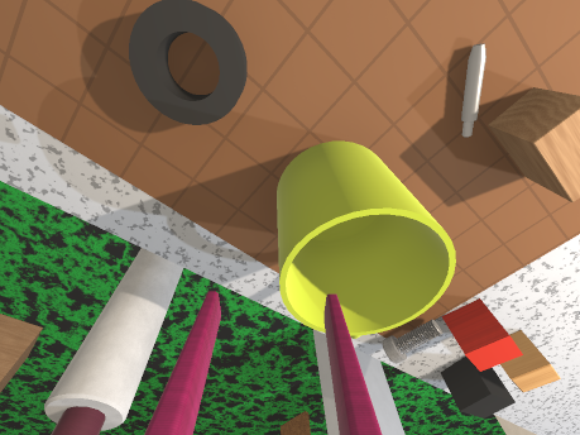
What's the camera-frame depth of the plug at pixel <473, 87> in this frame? Estimated at 164 millimetres.
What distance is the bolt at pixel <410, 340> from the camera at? Close to 288 millimetres.
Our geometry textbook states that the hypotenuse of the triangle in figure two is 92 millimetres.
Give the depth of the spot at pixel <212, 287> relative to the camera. Maybe 1392 millimetres.
